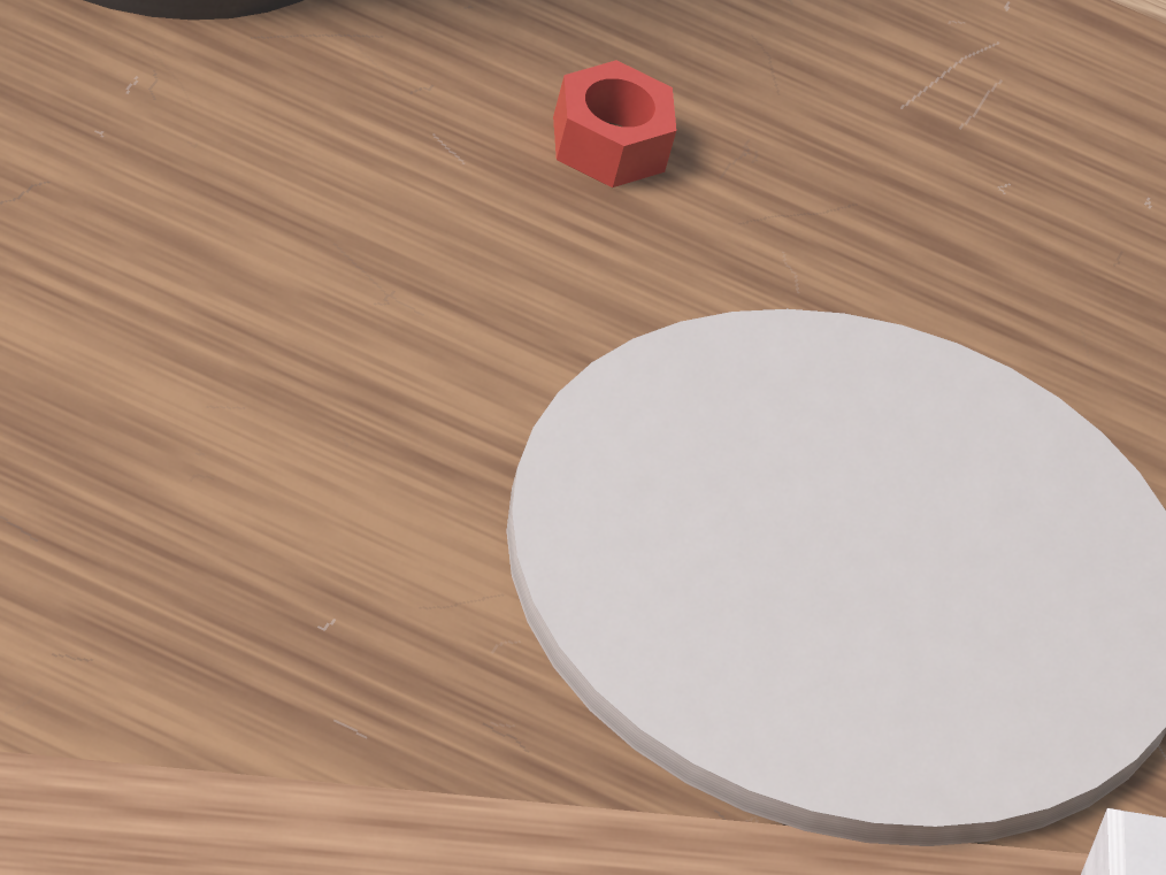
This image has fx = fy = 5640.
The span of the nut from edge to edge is 2 centimetres.
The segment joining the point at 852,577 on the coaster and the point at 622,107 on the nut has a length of 9 centimetres.
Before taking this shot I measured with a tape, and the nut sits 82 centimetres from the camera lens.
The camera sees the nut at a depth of 82 centimetres.
